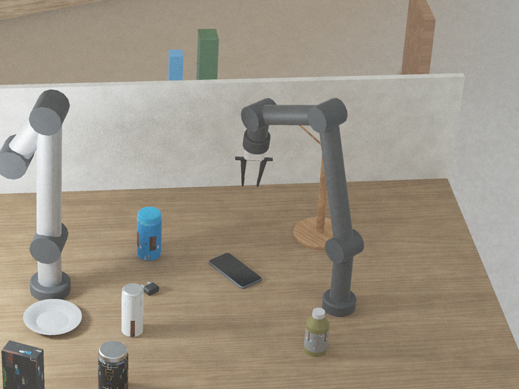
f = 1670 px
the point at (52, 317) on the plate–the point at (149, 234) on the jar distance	0.35 metres
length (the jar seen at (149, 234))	0.15 metres
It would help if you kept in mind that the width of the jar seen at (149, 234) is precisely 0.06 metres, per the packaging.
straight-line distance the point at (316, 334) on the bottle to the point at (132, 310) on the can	0.43 metres
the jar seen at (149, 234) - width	0.06 metres
